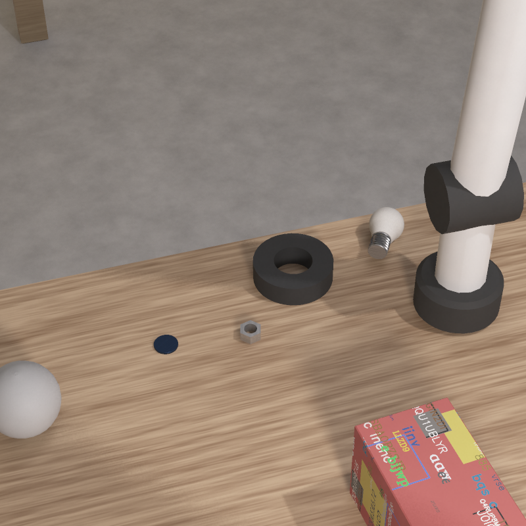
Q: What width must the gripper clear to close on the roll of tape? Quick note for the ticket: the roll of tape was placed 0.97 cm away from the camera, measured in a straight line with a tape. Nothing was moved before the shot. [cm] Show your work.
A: 0.97 cm can't be right, so I'll go by the picture.
Depth ≈ 96.8 cm
Endpoints: (253, 269), (333, 269)
Apparent size = 333 - 253 = 80 px
Focal length ≈ 1180 px
Actual size = depth · apparent size / focal length = 96.8 · 80 / 1180 = 6.6 cm
